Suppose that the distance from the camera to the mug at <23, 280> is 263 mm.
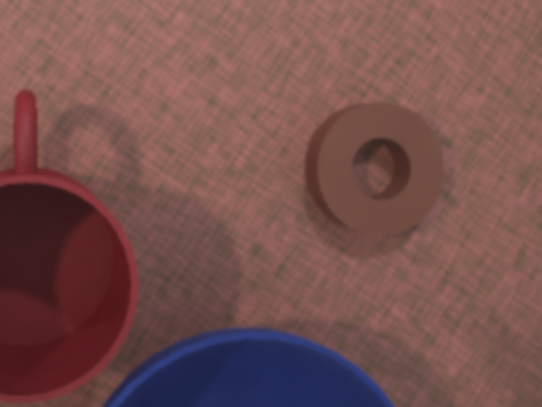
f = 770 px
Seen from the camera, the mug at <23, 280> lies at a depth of 263 mm.
